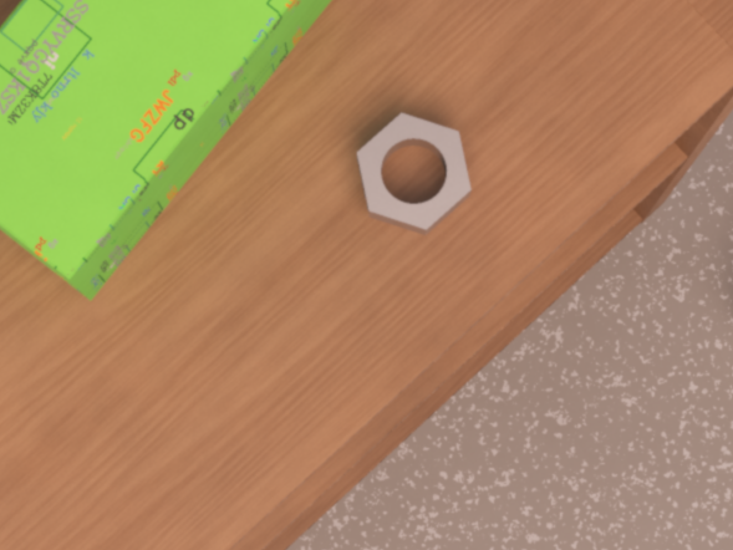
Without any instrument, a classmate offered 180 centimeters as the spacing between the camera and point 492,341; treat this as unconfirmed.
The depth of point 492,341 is 143.9 centimeters.
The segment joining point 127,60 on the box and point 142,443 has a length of 13 centimeters.
